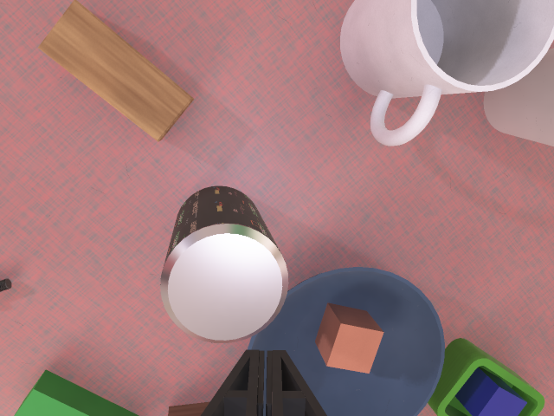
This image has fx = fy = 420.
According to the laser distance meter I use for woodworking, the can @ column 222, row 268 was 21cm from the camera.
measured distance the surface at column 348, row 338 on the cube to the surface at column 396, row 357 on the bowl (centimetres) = 7
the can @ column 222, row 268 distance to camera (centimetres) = 21
